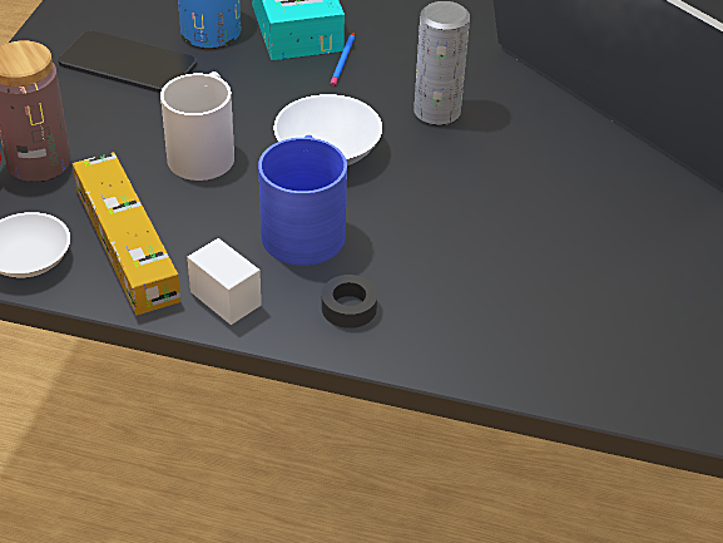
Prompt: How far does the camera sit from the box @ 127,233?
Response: 1.249 meters

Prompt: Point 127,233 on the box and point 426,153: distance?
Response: 0.354 meters

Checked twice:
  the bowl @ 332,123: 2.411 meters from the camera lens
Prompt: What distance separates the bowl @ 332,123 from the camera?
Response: 2.411 meters

